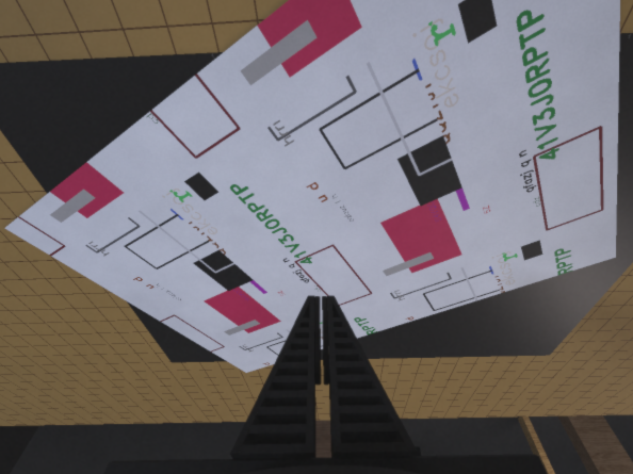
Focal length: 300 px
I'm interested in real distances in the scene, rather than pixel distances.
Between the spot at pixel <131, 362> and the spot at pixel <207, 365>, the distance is 6.8 cm.
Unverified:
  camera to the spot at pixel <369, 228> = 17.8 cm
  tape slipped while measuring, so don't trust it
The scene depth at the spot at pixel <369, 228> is 17.3 cm.
